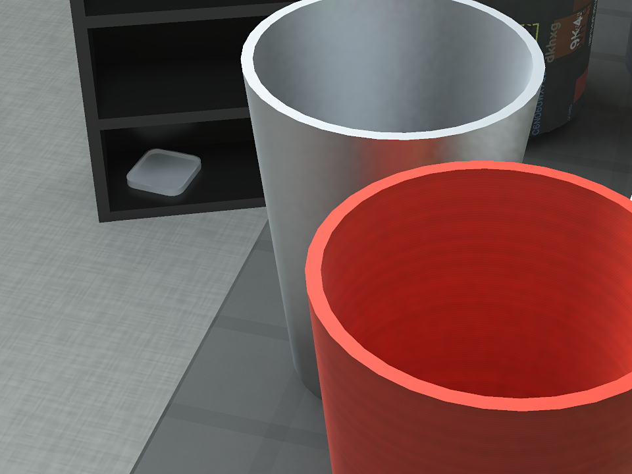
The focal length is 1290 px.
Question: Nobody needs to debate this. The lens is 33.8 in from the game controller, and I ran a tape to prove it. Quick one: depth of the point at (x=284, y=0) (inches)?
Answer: 68 in

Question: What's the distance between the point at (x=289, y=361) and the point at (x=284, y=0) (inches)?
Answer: 54.5 in

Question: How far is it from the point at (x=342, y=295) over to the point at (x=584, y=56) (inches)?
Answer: 9.6 in

